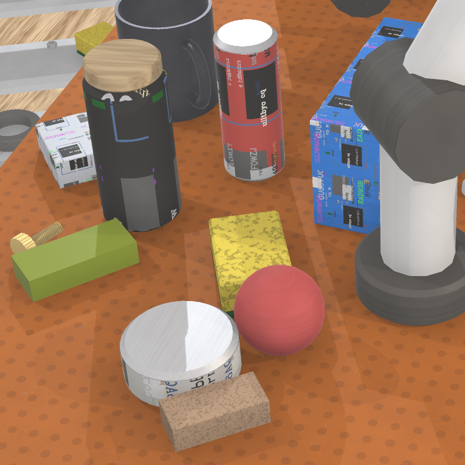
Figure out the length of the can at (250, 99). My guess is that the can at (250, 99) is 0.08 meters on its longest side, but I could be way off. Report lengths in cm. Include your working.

Distance: about 117.0 cm
Edges: (244, 20), (254, 180)
Apparent size = sqrt((254 - 244)^2 + (180 - 20)^2) = 160 px
Focal length: about 1380 px
Actual size = distance * apparent size / focal length = 117.0 * 160 / 1380 = 13.6 cm
